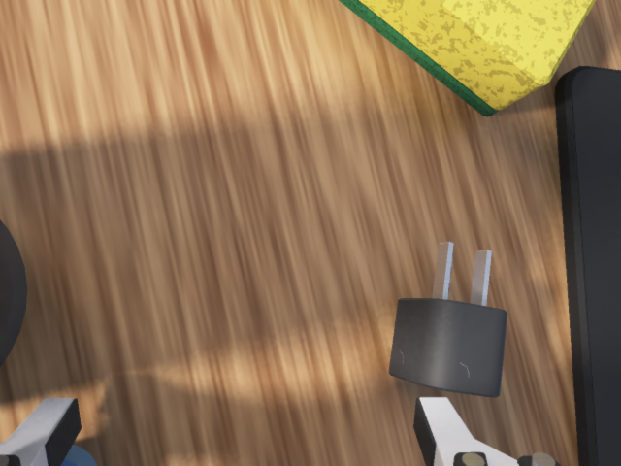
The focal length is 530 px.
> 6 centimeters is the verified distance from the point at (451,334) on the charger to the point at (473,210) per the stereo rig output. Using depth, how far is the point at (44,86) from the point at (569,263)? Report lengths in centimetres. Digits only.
18.3
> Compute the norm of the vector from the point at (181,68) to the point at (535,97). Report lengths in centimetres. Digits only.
12.9
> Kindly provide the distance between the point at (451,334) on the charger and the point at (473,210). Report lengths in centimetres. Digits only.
6
